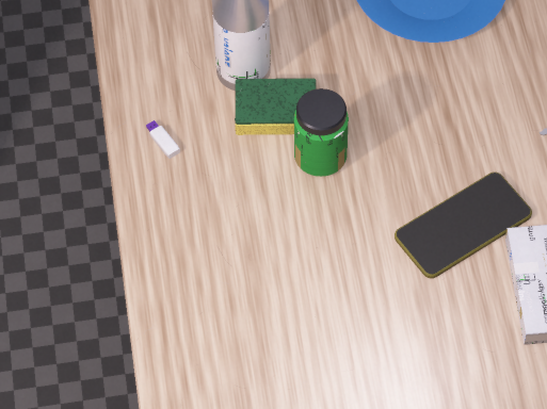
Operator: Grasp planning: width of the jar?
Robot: Probably around 0.06m.
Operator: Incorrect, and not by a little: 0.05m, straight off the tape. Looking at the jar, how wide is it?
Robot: That's given as 0.05m.
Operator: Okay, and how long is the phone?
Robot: 0.13m.
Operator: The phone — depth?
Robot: 1.79m from the camera.
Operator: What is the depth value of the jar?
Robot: The depth is 1.76m.
